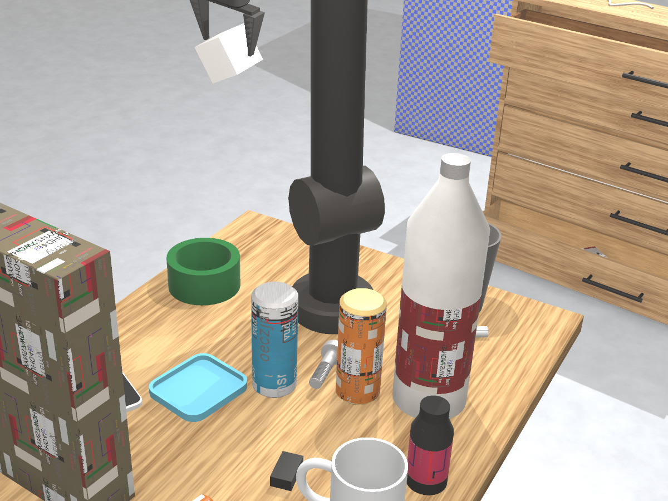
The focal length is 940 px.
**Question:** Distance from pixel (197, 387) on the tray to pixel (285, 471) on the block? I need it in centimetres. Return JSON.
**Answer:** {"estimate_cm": 18.3}

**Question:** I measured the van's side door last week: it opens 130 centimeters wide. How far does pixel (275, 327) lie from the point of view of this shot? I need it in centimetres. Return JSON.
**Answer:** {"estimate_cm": 104.5}

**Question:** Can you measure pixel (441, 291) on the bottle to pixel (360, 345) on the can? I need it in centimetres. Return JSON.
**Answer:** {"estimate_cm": 12.1}

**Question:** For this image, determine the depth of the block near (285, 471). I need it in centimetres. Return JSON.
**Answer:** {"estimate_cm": 98.1}

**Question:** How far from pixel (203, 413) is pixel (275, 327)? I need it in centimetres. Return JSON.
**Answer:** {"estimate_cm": 13}

